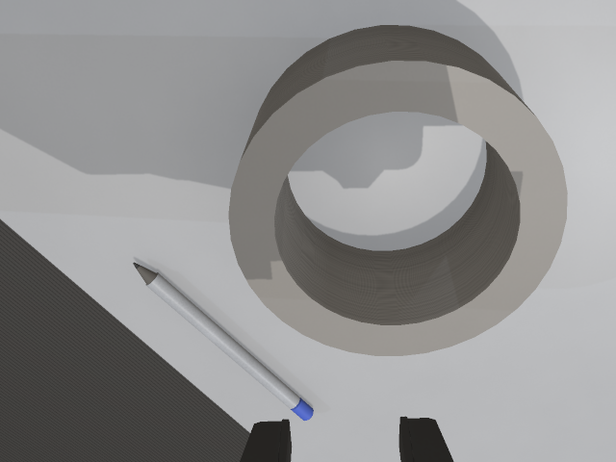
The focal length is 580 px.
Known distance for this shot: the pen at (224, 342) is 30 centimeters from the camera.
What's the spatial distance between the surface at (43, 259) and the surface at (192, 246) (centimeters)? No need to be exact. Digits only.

127

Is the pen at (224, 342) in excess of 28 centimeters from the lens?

Yes

